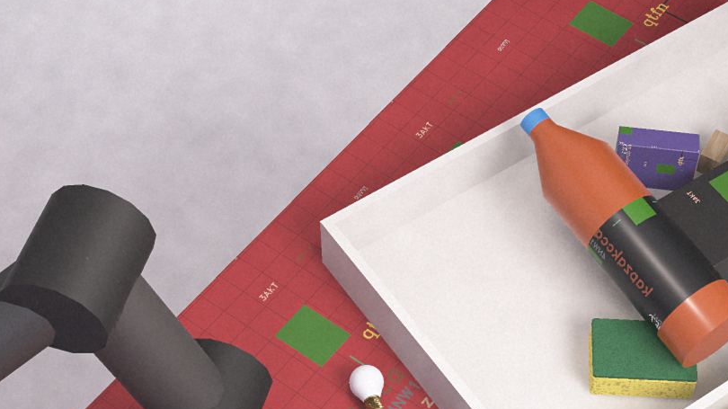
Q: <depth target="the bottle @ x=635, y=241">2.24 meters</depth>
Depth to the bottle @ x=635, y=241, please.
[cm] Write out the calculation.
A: Distance from the camera = 224.0 cm (as stated)
Answer: 224.0 cm
